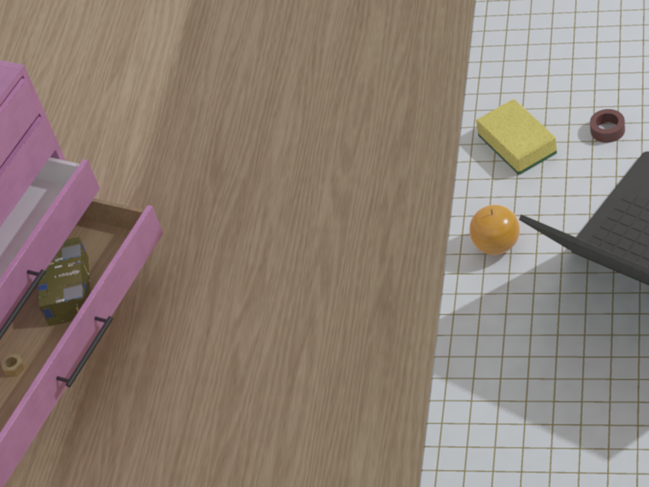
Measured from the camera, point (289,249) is 336 cm away.
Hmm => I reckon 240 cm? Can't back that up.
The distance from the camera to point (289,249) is 336 cm.
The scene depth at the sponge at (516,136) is 227 cm.
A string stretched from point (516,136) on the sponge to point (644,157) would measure 18 cm.
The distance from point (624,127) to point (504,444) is 55 cm.
